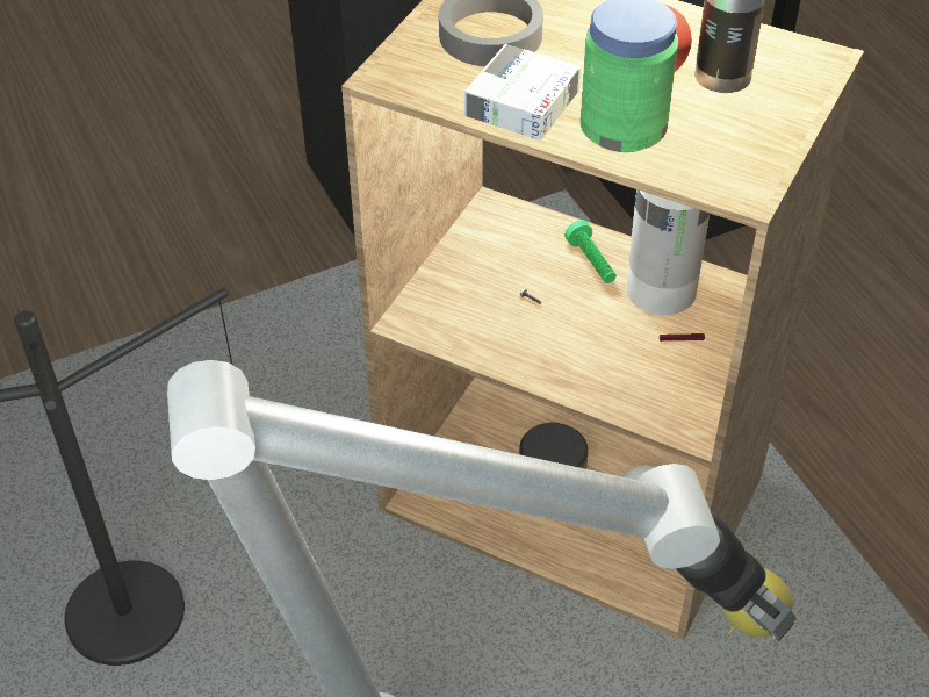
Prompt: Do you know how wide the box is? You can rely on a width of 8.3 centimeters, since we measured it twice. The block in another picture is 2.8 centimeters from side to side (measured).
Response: 8.3 centimeters wide.

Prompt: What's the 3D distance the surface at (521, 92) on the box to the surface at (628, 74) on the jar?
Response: It comes to 11.6 centimeters.

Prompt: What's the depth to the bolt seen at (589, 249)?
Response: It's 157.7 centimeters away.

